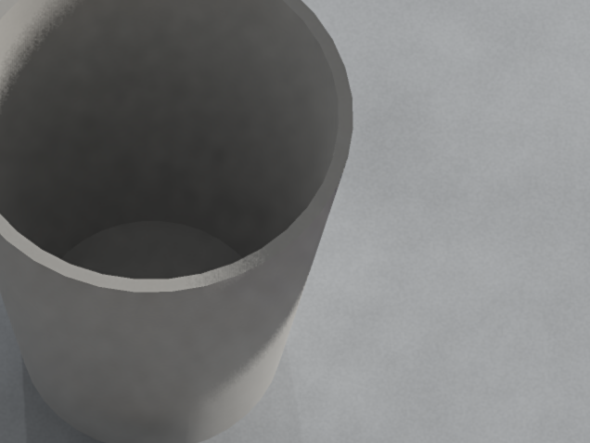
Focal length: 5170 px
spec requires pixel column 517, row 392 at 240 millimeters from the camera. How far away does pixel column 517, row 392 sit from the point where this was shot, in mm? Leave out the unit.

1163

